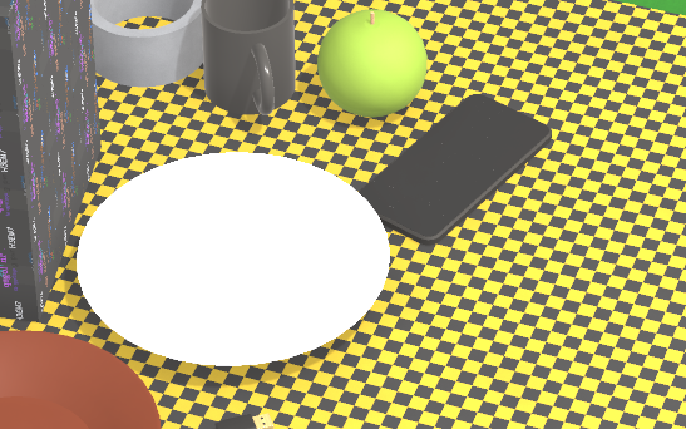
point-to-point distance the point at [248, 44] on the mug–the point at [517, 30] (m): 0.23
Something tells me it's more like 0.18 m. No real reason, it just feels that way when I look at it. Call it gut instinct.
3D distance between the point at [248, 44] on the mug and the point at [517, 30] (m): 0.23
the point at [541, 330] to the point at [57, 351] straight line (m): 0.33
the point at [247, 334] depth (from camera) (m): 2.1
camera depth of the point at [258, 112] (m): 2.28
